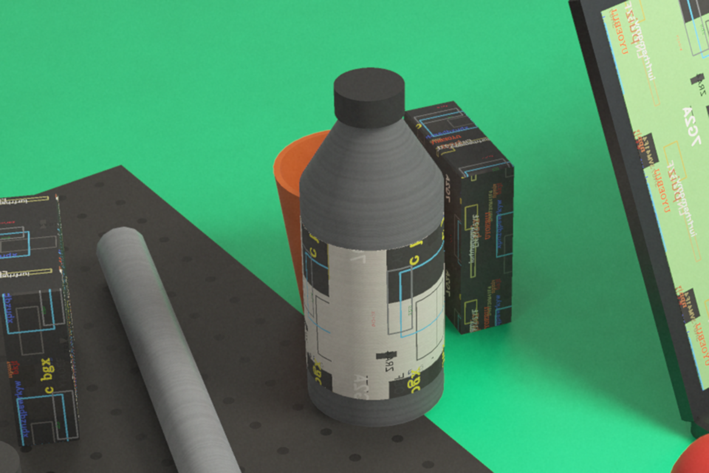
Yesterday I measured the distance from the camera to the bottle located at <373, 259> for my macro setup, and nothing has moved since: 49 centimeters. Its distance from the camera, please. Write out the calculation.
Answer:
Depth ≈ 49.0 cm, as given
No estimate is needed, so the answer is 49.0 cm.
